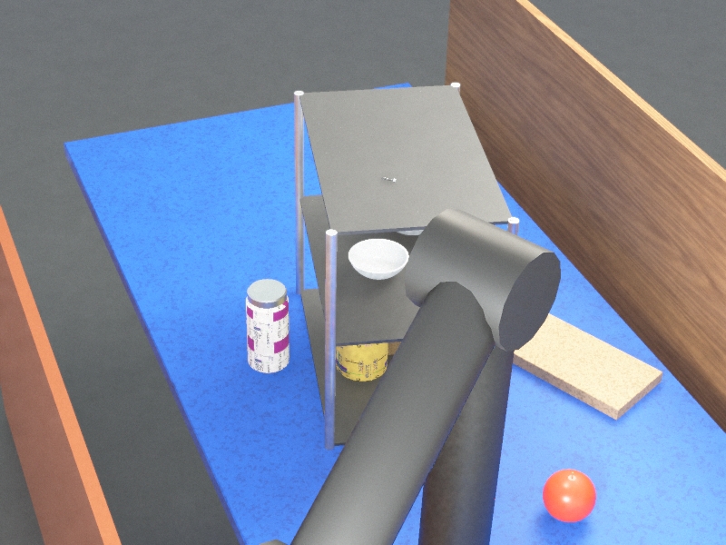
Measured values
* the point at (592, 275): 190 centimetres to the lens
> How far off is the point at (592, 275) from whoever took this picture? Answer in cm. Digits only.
190
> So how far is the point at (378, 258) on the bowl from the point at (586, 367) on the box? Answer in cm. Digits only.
28
